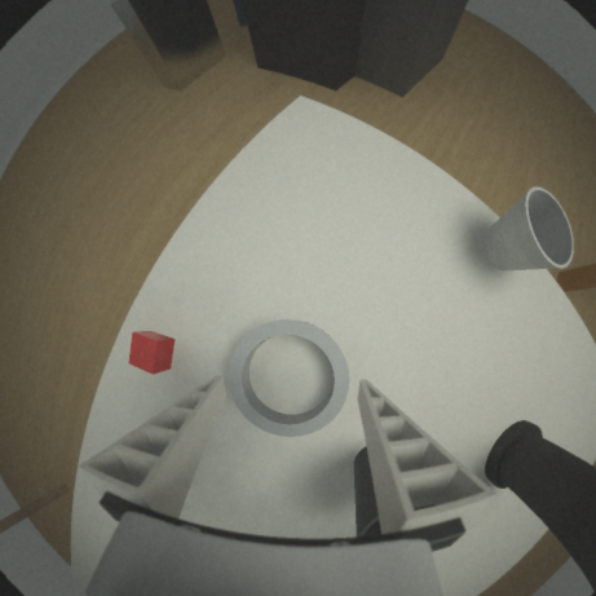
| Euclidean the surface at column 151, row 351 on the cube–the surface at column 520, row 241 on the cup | 33.7 cm |
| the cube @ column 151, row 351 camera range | 19.6 cm |
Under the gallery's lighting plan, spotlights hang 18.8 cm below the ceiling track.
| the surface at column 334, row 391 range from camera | 18.9 cm |
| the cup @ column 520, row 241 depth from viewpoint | 15 cm |
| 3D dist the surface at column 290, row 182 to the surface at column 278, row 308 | 12.6 cm |
